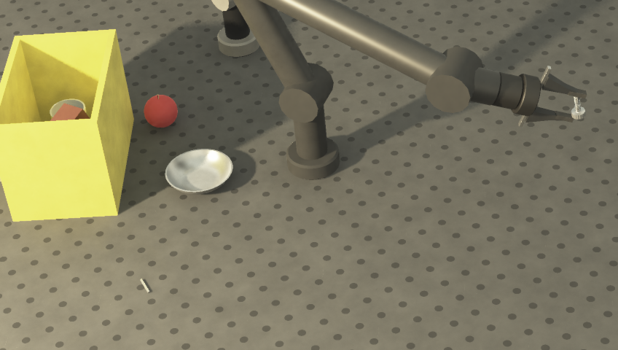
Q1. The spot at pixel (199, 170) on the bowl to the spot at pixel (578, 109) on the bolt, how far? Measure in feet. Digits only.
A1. 2.5

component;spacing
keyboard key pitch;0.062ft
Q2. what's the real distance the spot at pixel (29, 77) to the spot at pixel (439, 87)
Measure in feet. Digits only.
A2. 3

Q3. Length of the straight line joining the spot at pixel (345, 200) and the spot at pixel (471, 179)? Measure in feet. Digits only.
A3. 0.8

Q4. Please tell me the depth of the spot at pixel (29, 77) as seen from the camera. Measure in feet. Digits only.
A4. 9

